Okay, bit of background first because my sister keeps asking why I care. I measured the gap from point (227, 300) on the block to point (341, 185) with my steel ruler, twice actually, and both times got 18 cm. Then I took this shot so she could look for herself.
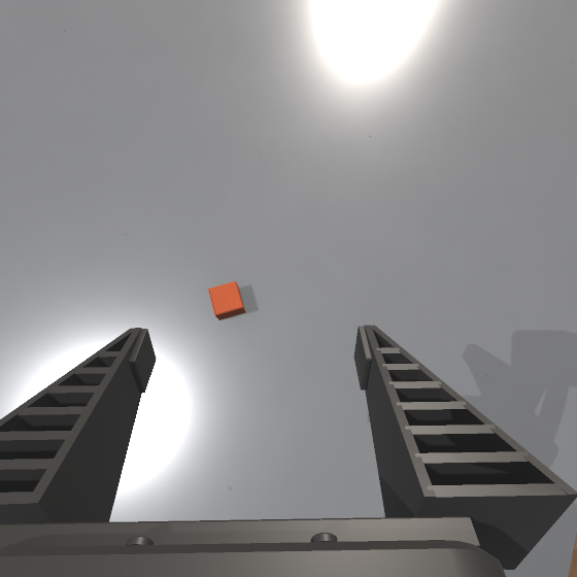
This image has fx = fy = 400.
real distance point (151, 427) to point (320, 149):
34 cm
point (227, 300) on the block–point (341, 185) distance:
18 cm
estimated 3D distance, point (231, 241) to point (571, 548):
42 cm
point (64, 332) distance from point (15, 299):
6 cm
